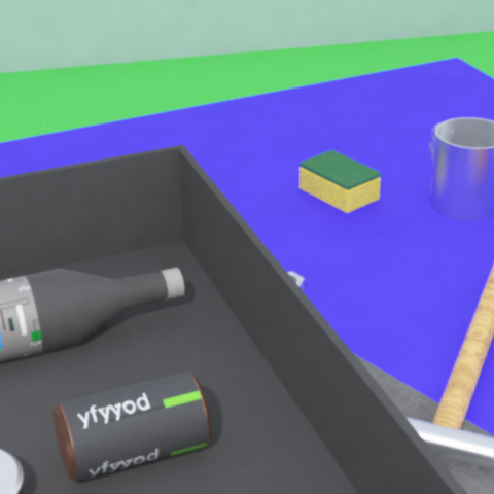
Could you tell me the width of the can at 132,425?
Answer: In reality, the can at 132,425 is 2.5 inches wide.
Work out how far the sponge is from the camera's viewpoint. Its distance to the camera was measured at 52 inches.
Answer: The sponge sits 52 inches from the camera.
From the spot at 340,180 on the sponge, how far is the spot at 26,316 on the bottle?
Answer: Measured point to point, the spot at 340,180 on the sponge and the spot at 26,316 on the bottle are 17.8 inches apart.
